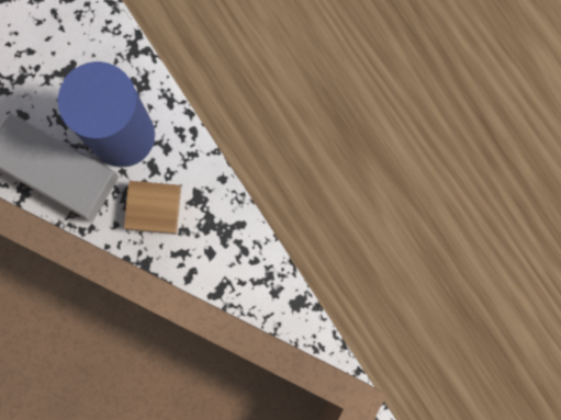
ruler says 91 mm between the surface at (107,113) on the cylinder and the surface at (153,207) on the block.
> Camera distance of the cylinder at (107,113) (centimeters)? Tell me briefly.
The camera is 49.7 centimetres from the cylinder at (107,113).
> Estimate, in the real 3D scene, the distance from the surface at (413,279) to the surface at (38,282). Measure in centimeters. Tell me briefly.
It comes to 96.8 centimetres.
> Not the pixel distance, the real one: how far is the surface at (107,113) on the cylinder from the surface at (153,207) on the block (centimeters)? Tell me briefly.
9.1 centimetres
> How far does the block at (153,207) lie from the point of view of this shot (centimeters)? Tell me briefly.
57.6 centimetres.
